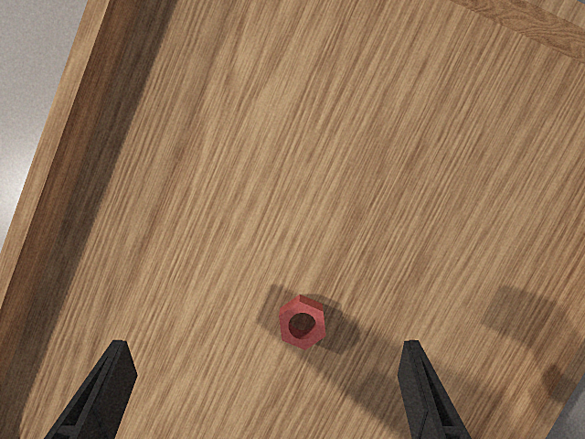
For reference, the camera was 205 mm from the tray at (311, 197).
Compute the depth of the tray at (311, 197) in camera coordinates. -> 205 mm
